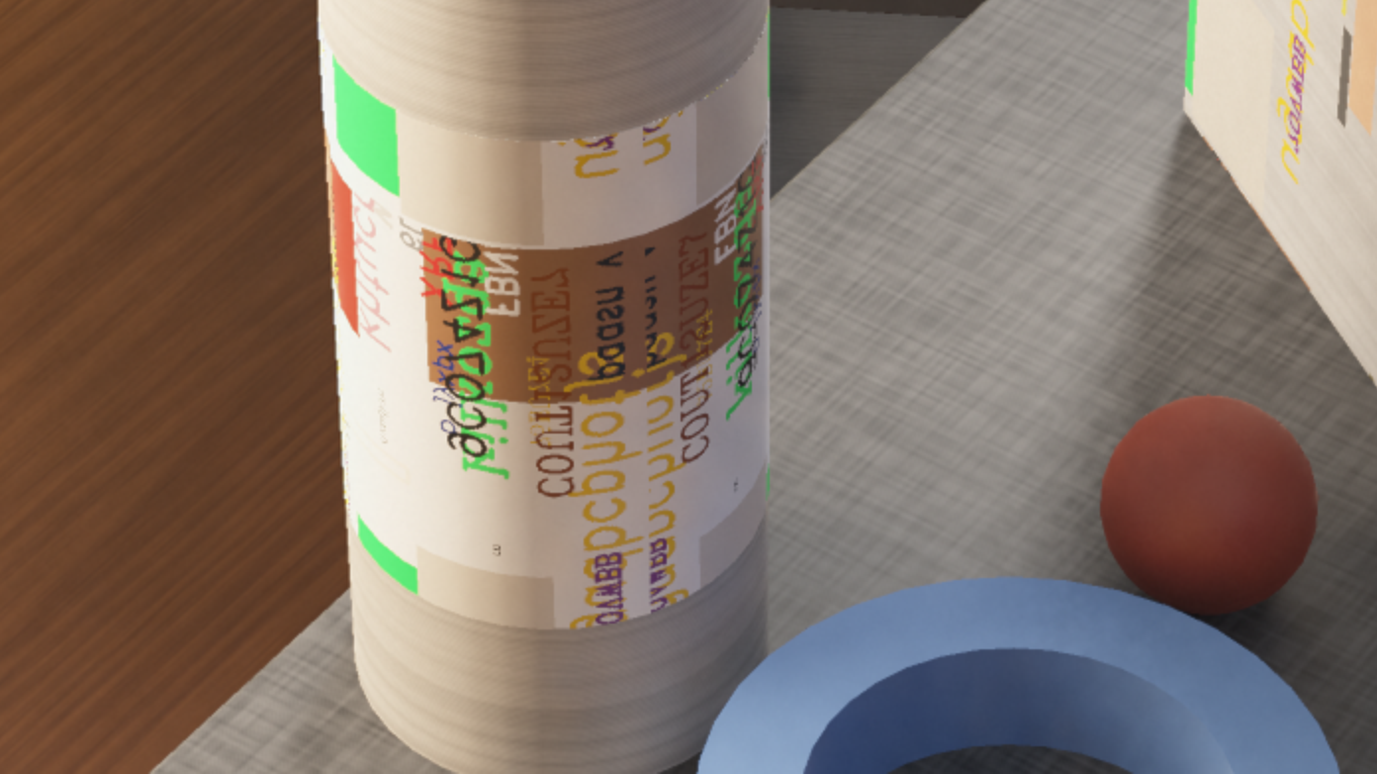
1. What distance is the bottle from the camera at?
The bottle sits about 0.998 m away.
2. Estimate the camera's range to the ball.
1.106 m, roughly.
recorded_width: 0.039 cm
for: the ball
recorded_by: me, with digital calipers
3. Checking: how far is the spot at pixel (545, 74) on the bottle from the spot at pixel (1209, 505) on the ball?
Somewhere around 0.179 m.
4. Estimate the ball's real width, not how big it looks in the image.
Roughly 0.039 m. The 0.039 cm figure must have the wrong number or unit.
